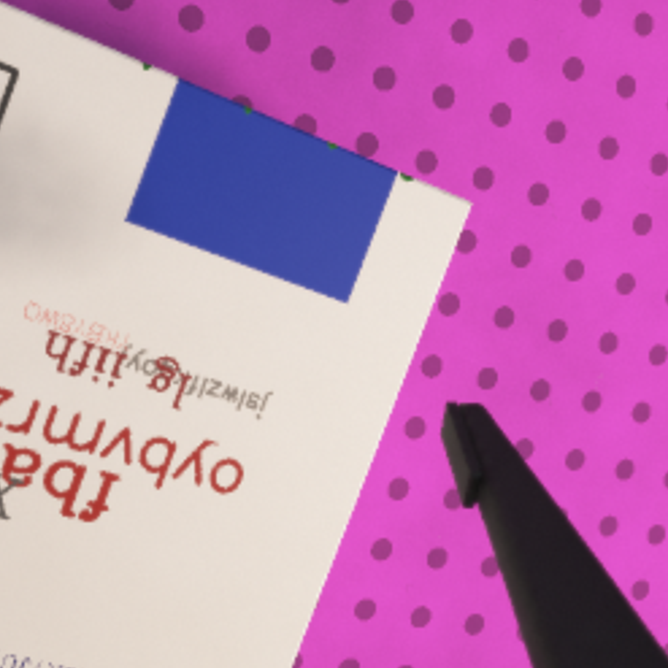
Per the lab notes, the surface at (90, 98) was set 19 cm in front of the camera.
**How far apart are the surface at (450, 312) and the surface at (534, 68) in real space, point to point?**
~8.6 cm

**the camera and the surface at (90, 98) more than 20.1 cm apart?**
no

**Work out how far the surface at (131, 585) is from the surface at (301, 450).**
~5.2 cm

